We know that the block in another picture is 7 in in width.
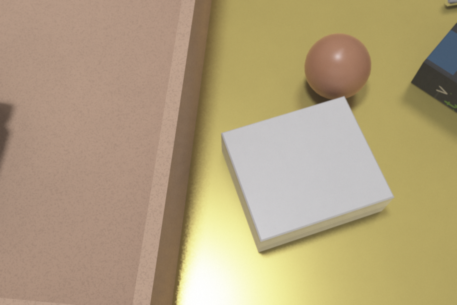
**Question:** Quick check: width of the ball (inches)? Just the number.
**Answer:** 1.6

